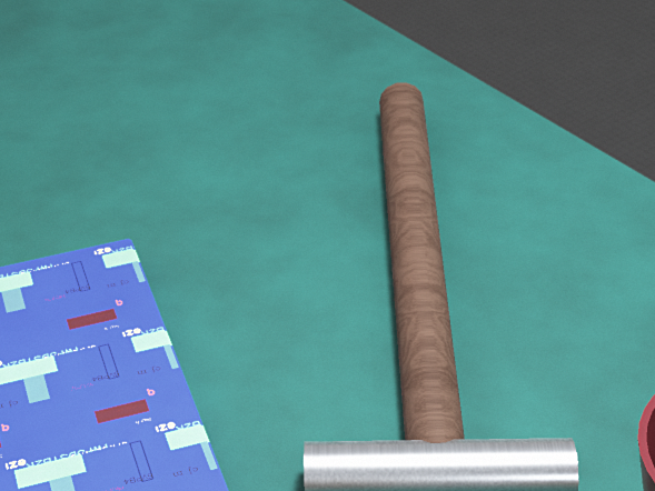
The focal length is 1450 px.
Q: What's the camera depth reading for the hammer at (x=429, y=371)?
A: It's 0.638 metres away.
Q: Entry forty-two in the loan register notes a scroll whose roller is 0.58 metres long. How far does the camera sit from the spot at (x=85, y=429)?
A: Its depth is about 0.624 metres.
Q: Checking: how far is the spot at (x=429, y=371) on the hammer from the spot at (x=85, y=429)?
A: About 0.151 metres apart.
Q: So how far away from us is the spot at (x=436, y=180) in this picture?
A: Close to 0.794 metres.
